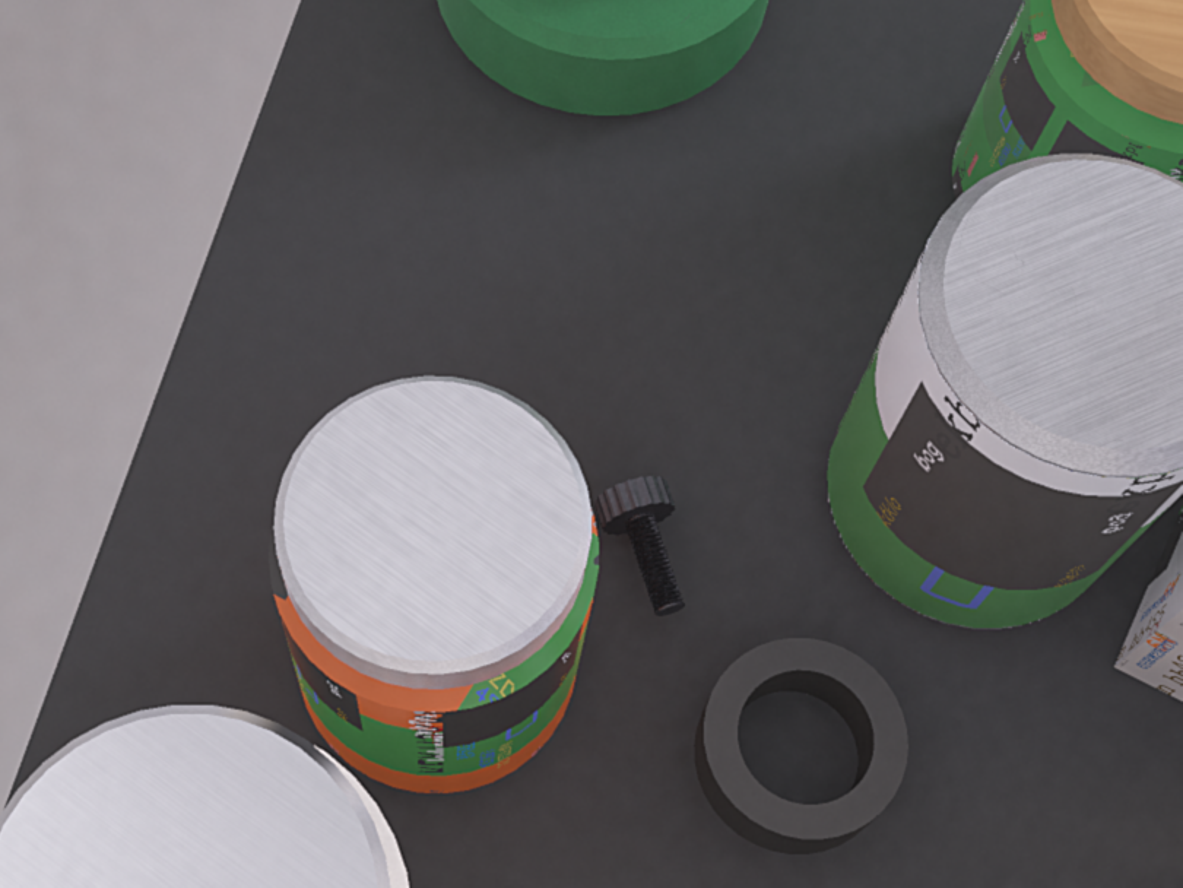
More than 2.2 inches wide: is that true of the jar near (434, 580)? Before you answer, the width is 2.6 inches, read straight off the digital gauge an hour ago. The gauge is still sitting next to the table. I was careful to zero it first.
Yes
